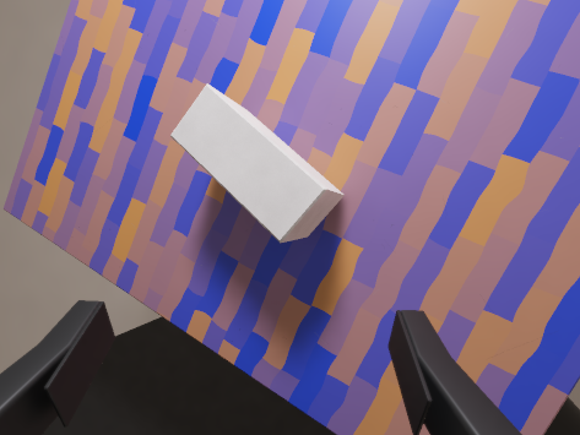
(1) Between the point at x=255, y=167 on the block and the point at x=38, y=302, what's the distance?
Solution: 185.4 cm
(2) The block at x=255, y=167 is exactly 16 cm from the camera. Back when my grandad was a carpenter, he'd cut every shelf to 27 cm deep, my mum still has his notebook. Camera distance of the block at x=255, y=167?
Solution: 16 cm, going by the figure you gave.
